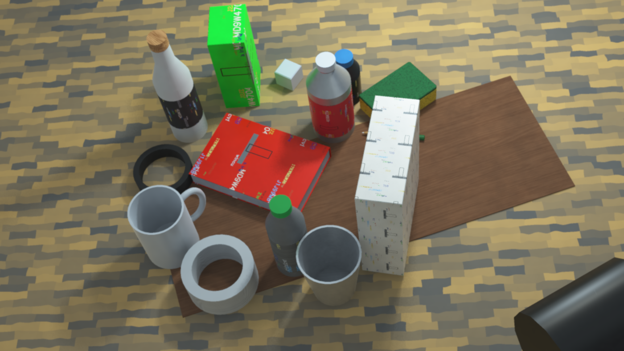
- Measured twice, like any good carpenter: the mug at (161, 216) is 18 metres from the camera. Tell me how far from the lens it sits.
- 18 metres can't be right. It looks like about 1.34 metres.
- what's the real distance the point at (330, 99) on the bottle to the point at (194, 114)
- 0.23 metres
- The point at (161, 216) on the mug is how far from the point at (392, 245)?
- 0.37 metres
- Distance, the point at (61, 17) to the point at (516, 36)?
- 0.84 metres
